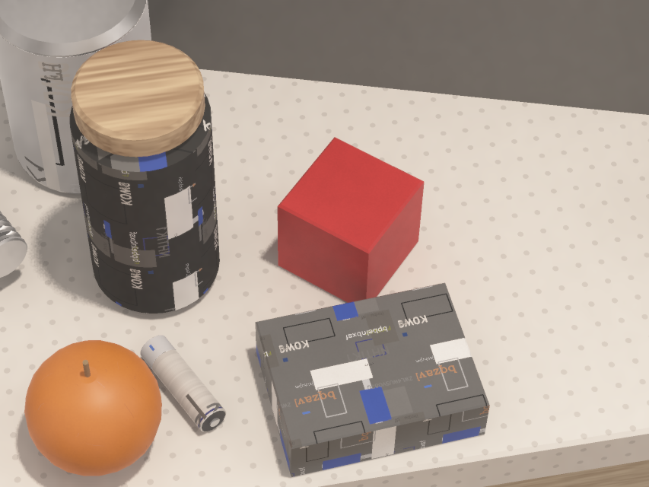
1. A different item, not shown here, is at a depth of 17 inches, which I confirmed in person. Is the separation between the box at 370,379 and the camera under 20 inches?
No
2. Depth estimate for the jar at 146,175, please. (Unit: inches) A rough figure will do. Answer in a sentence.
The jar at 146,175 has a depth from the camera of 29 inches.
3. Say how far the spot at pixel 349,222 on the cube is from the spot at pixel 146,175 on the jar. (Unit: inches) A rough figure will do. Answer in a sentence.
From the spot at pixel 349,222 on the cube to the spot at pixel 146,175 on the jar it is 4 inches.
